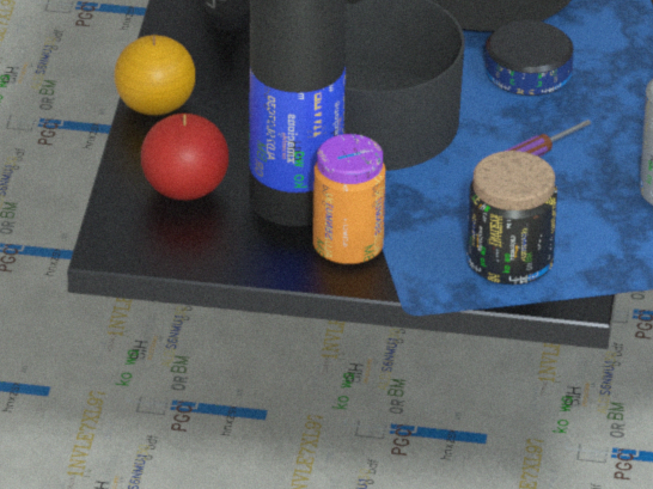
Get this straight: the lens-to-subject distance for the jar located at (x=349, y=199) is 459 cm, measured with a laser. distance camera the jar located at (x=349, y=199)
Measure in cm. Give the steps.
Depth ≈ 459.0 cm (as stated)
There's nothing to calculate: the depth is 459.0 cm.
